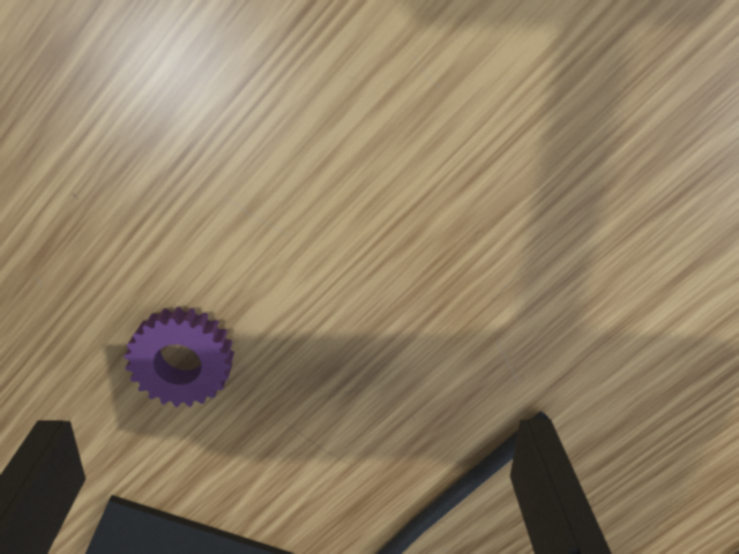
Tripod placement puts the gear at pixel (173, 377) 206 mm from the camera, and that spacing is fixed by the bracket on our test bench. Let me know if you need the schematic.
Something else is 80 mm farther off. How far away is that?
286 mm.
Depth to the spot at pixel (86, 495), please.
About 233 mm.
